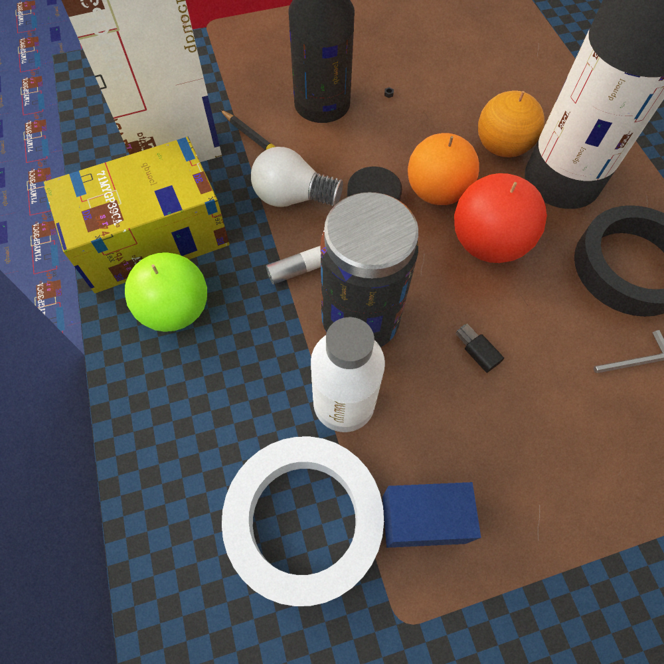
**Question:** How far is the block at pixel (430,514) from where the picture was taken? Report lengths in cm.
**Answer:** 36.6 centimetres

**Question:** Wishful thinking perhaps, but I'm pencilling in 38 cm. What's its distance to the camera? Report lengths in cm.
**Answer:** 36.6 centimetres

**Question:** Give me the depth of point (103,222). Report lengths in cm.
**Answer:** 44.1 centimetres

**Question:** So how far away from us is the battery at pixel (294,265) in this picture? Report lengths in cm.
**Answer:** 48.3 centimetres

